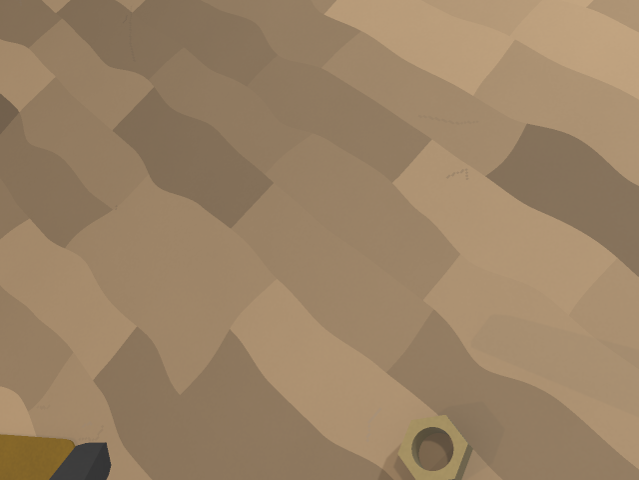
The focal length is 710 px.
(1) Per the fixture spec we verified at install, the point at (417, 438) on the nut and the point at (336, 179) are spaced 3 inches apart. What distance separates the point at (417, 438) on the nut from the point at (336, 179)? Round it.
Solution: 3 inches
